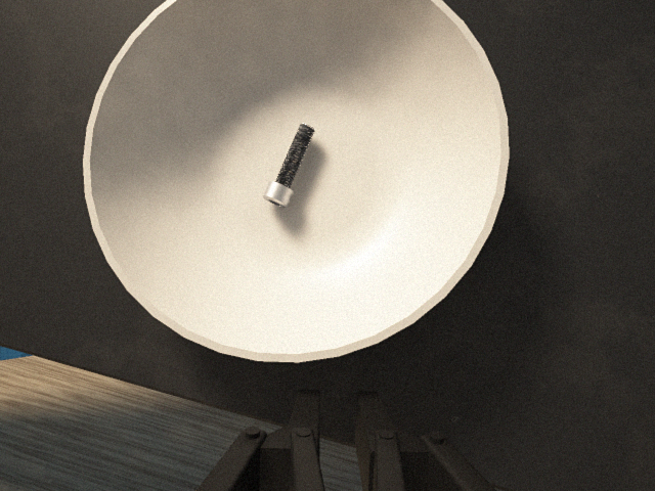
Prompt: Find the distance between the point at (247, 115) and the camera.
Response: 19.6 cm

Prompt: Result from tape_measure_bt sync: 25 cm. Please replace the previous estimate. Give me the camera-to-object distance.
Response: 25 cm

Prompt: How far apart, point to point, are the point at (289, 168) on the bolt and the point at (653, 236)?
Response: 21 cm

